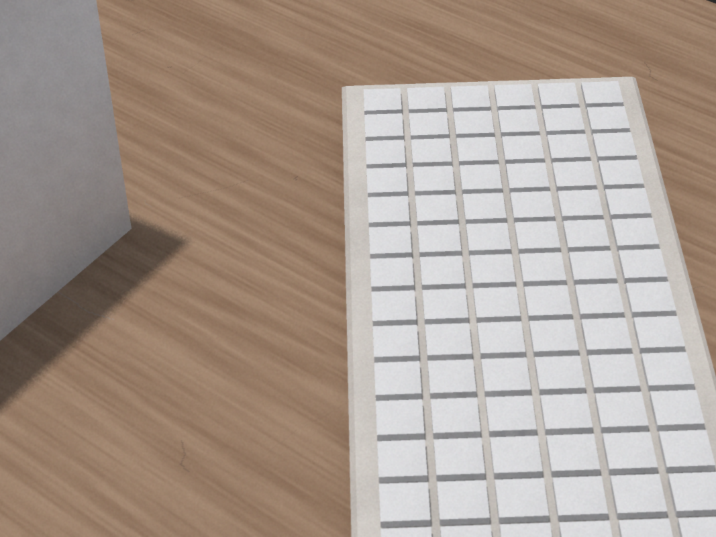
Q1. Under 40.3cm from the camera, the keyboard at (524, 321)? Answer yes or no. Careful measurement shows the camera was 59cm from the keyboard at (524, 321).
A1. no

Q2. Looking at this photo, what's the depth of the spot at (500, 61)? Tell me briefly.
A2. Measured from the camera, the spot at (500, 61) is 74.6cm away.

